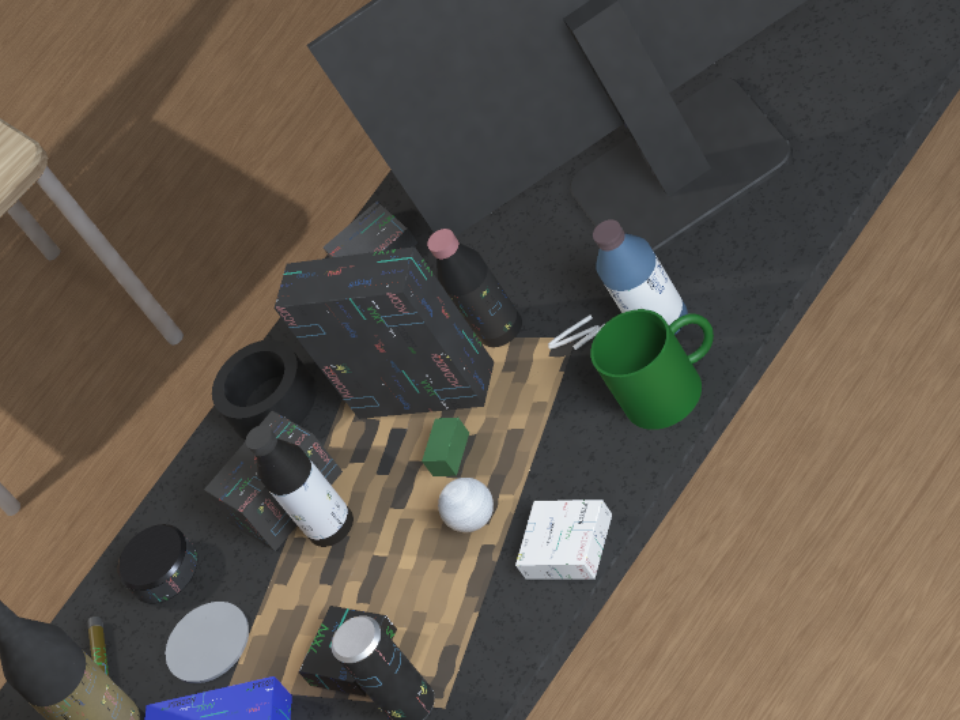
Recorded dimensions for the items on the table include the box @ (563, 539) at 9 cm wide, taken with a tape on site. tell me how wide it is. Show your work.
Real size ~ 9.0 cm, as given
Answer: 9.0 cm
